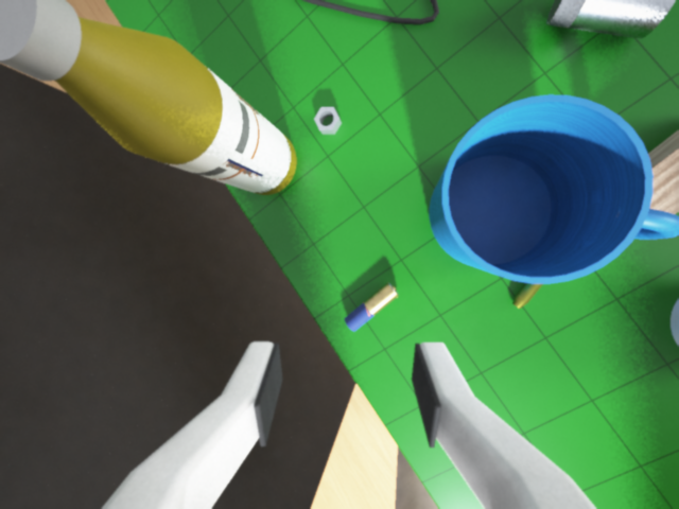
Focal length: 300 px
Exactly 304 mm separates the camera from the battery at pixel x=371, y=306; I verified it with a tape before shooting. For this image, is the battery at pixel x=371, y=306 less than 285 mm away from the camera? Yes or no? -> no
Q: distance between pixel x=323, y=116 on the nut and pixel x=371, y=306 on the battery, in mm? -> 210 mm
